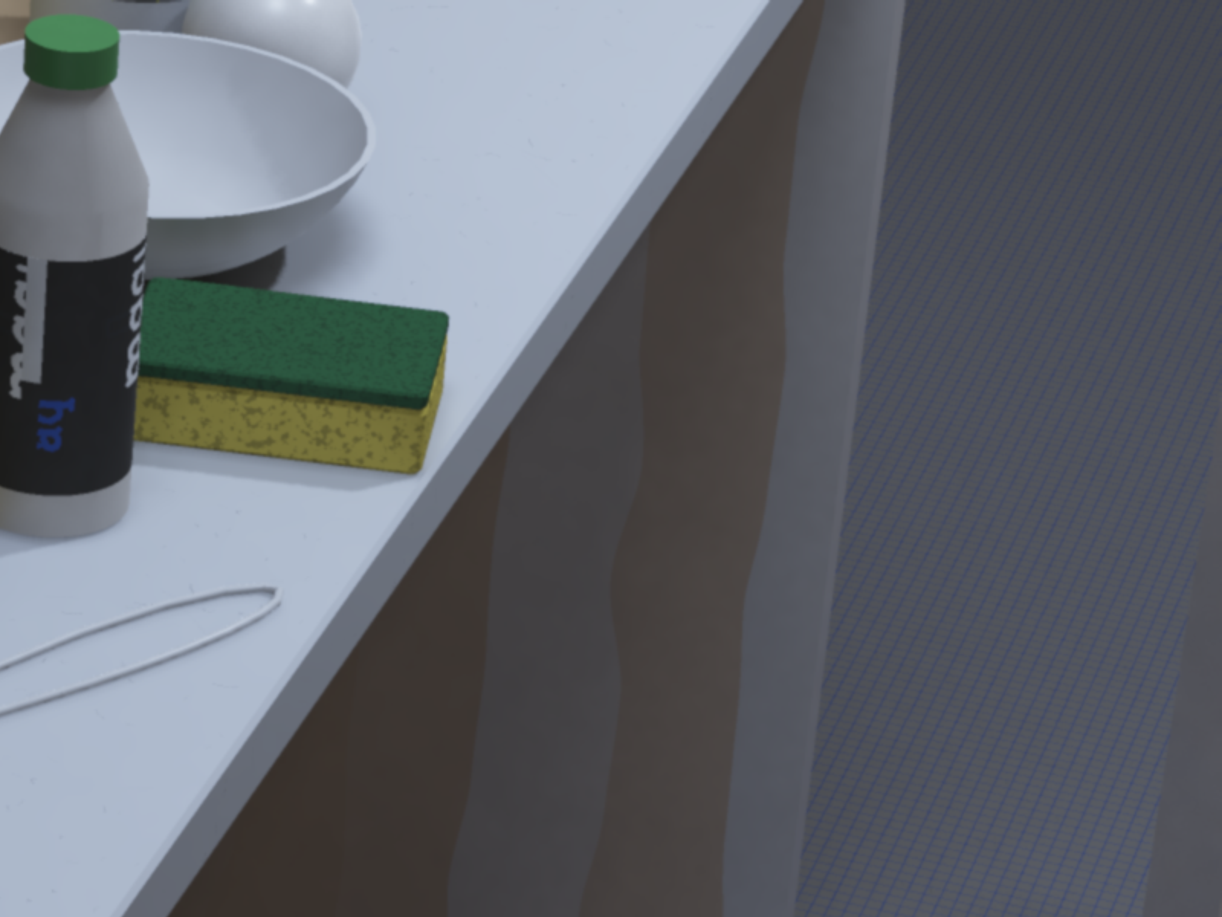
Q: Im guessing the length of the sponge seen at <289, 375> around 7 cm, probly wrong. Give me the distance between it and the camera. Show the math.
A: Actual size ≈ 10.1 cm
Endpoints: (140, 358), (440, 394)
Size in the image = √((440 - 140)² + (394 - 358)²) = 302 px
Focal length ≈ 6300 px
Distance from the camera = focal length × actual size / size in the image = 6300 × 10.1 / 302 = 210.7 cm
